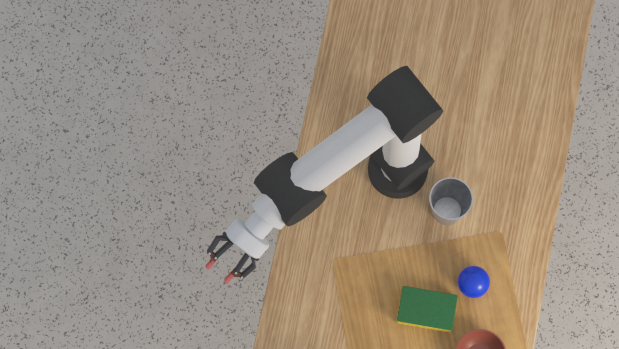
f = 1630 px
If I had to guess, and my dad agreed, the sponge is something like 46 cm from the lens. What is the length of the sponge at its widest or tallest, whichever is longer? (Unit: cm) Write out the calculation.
Distance from the camera ≈ 334.9 cm
Edge pixels: (399, 304), (454, 313)
Span in pixels = √((454 − 399)² + (313 − 304)²) = 56 px
Real span = distance from the camera × span in pixels / focal length = 334.9 × 56 / 1630 = 11.5 cm
